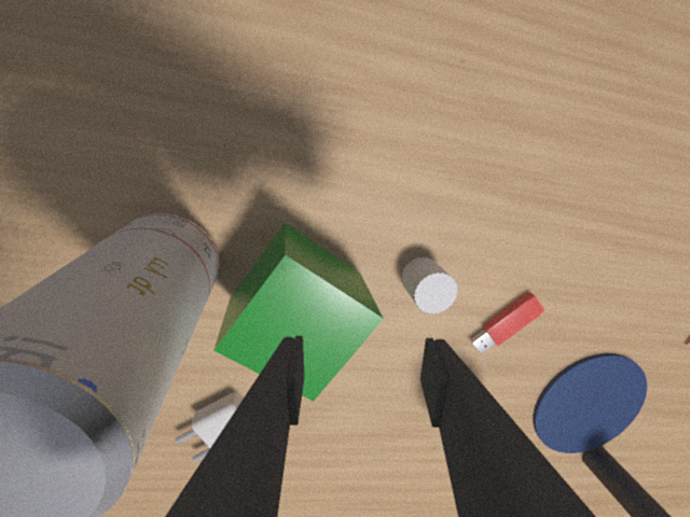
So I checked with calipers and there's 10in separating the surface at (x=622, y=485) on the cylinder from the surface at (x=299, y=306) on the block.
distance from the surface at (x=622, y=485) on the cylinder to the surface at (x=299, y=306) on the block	10in.
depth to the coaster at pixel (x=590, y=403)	9.6in.
